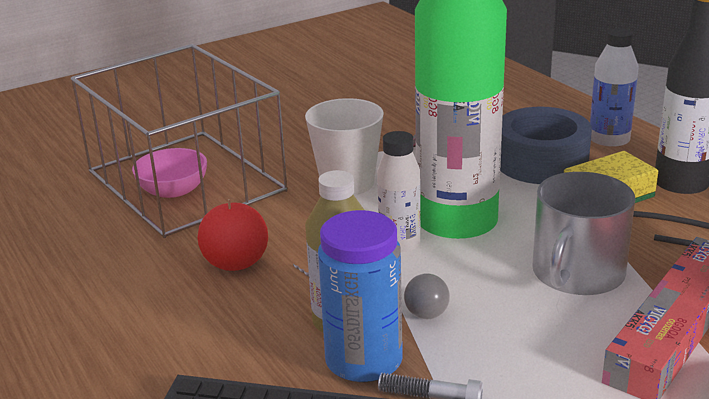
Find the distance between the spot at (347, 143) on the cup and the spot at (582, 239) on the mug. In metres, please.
0.289 metres

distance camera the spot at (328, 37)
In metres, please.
1.542 metres

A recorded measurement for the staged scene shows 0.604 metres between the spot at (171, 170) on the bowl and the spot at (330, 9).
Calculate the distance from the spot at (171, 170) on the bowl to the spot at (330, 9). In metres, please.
0.604 metres

